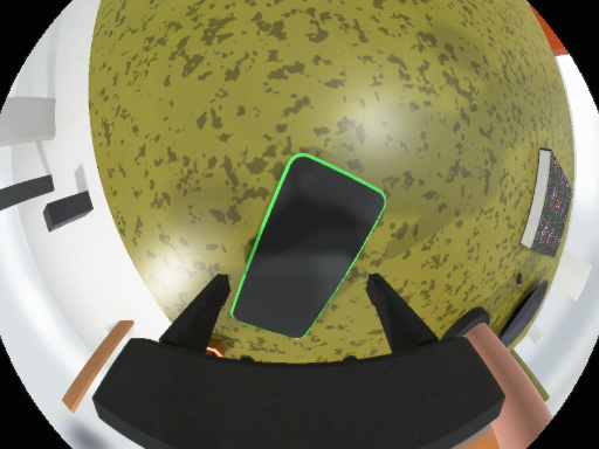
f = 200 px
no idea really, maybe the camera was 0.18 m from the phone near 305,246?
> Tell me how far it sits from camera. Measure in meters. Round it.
0.13 m
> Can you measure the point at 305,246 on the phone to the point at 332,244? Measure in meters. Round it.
0.02 m
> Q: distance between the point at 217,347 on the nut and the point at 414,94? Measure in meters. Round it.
0.28 m
